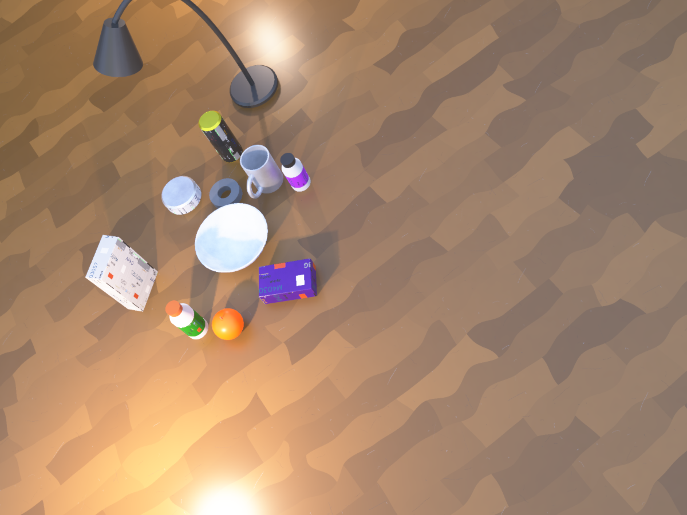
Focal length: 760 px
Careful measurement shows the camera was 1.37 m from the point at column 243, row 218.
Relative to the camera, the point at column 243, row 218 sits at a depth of 1.37 m.
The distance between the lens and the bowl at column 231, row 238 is 1.37 m.
